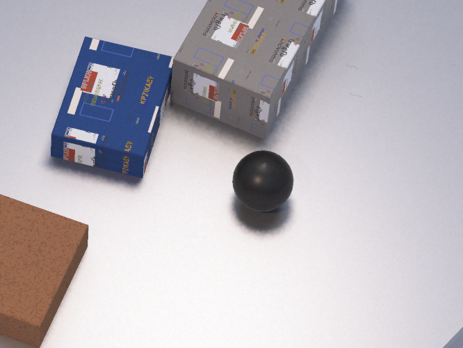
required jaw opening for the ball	4 cm
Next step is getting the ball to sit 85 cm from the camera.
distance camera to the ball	193 cm
